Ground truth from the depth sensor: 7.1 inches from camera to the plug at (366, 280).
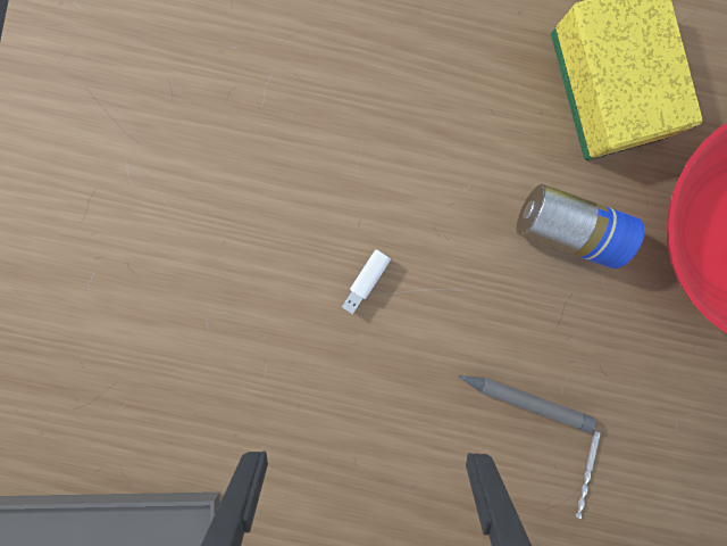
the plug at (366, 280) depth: 7.1 inches.
